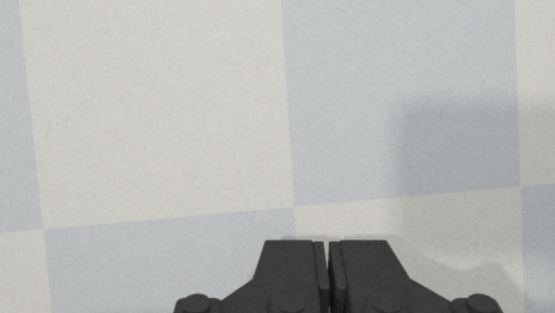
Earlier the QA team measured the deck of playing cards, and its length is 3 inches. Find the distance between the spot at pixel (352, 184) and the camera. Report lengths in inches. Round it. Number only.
5
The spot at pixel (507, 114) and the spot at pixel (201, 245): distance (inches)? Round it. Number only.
3
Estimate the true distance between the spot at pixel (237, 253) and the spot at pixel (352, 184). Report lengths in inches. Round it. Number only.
1
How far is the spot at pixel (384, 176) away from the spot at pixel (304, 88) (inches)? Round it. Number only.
1
